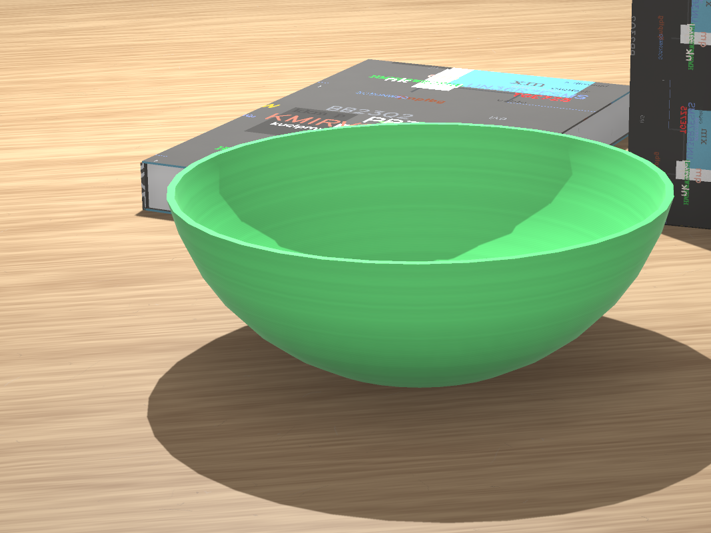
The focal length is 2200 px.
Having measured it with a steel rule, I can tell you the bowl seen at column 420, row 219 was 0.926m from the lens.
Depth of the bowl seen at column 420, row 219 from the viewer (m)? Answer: 0.926
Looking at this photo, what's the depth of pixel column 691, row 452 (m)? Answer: 0.76
